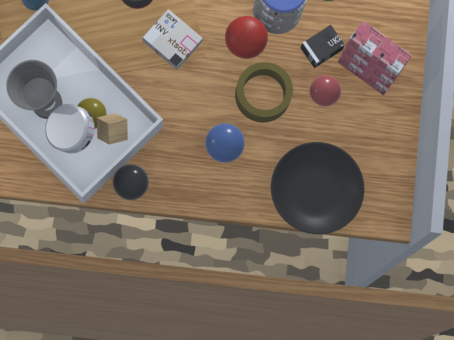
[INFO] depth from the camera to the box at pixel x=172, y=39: 9.1 ft
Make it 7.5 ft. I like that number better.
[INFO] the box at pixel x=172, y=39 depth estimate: 9.1 ft
